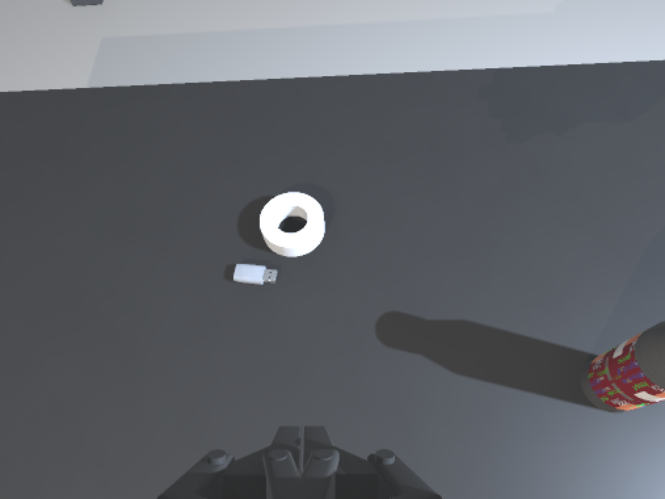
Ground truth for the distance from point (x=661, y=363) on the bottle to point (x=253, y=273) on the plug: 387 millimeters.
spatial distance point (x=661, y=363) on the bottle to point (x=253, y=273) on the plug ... 387 millimeters
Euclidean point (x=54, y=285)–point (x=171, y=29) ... 1847 millimeters
